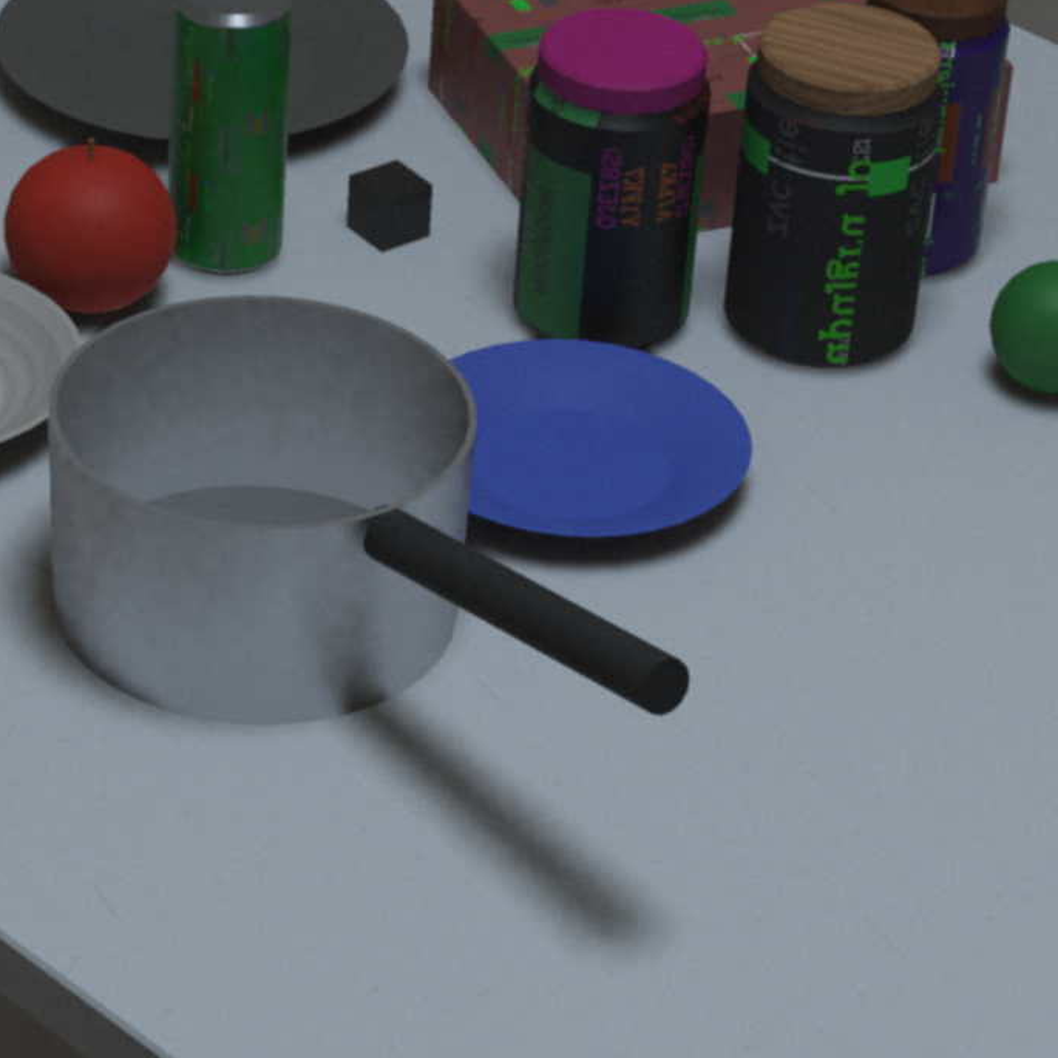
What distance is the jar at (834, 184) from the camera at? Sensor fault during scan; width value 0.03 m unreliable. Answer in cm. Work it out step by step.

Physical span ≈ 8.4 cm
Edges: (738, 173), (931, 198)
Span in pixels = sqrt((931 - 738)^2 + (198 - 173)^2) = 195 px
Focal length ≈ 4590 px
Depth = focal length * physical span / span in pixels = 4590 * 8.4 / 195 = 197.7 cm
